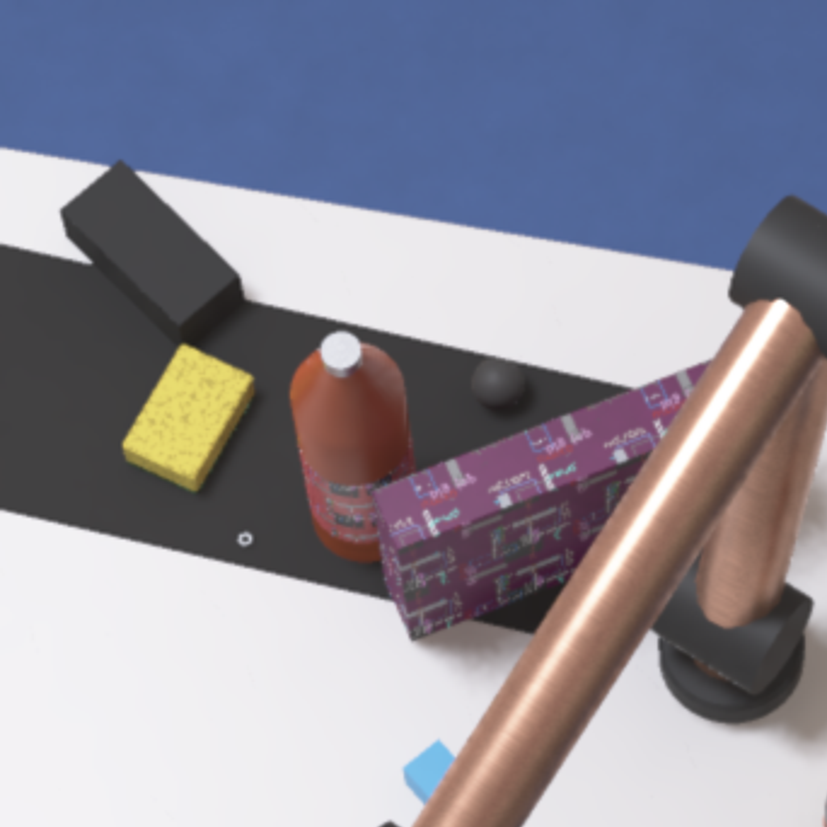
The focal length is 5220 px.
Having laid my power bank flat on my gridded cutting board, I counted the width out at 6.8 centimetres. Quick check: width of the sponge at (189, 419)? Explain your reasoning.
Distance ~ 422.5 cm
Edges: (150, 396), (227, 441)
Apparent size = sqrt((227 - 150)**2 + (441 - 396)**2) = 89 px
Real size = distance * apparent size / focal length = 422.5 * 89 / 5220 = 7.2 cm
